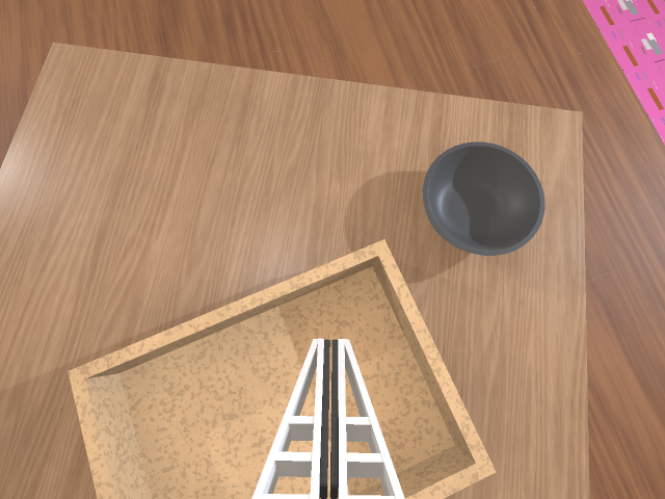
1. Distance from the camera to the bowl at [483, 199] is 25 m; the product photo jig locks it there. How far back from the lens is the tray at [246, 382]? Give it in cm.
Roughly 22.1 centimetres
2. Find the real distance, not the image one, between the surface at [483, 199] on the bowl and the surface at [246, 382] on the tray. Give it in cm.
Roughly 20.1 centimetres
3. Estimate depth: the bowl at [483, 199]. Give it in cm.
I think there's been a mix-up: it looks like 25 centimetres, not 25 m.
